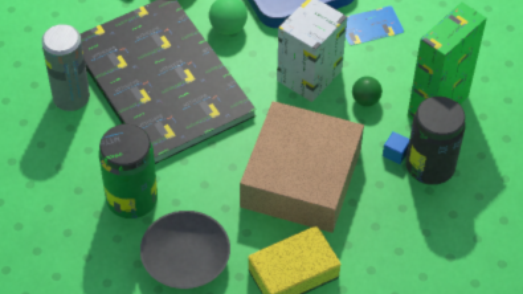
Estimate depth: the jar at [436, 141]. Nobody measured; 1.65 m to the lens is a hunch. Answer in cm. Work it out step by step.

Actual size ≈ 6.7 cm
Edges: (411, 135), (462, 145)
Size in the image = sqrt((462 - 411)^2 + (145 - 135)^2) = 52 px
Focal length ≈ 1320 px
Depth = focal length * actual size / size in the image = 1320 * 6.7 / 52 = 170.1 cm
